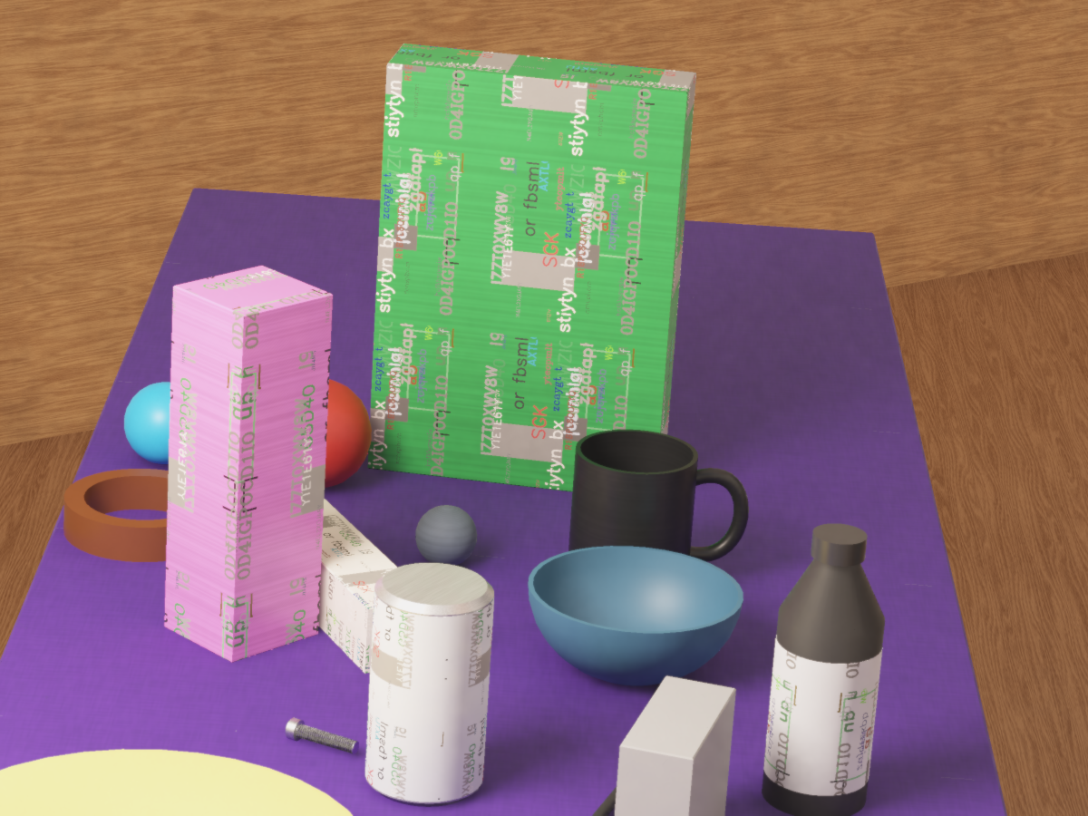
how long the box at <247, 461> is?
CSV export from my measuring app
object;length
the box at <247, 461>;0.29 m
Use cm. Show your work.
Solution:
Physical size = 29.0 cm (your figure)
No estimate is needed, so the answer is 29.0 cm.
